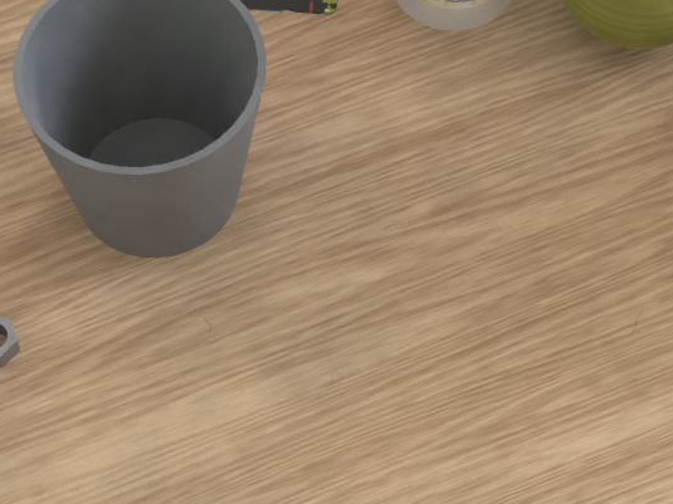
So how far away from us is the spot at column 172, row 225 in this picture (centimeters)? 88.3 centimeters
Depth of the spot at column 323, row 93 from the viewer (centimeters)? 94.6 centimeters
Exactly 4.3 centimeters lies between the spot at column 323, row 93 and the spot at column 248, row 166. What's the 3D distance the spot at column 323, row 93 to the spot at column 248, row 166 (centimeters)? 4.3 centimeters
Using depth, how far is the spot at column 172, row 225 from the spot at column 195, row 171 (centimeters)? 4.3 centimeters
